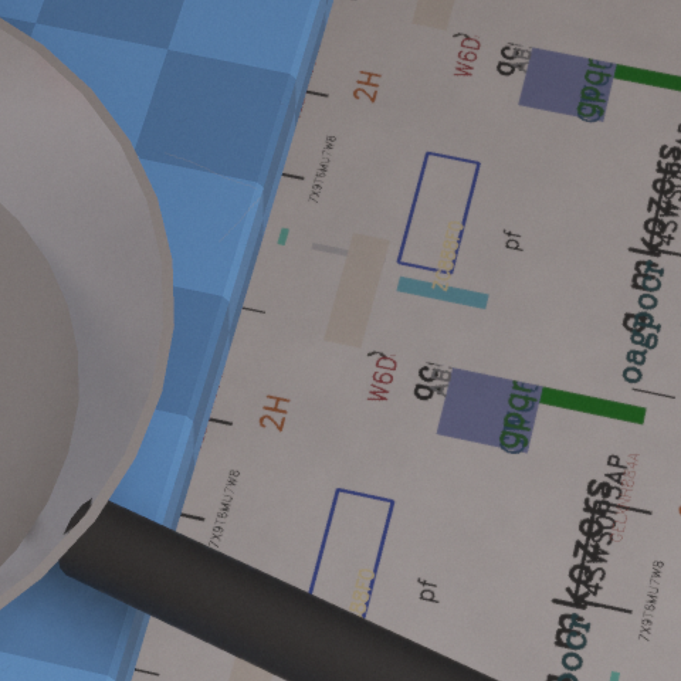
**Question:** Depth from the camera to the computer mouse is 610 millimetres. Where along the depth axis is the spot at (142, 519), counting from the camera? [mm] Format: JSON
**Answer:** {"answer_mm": 787}

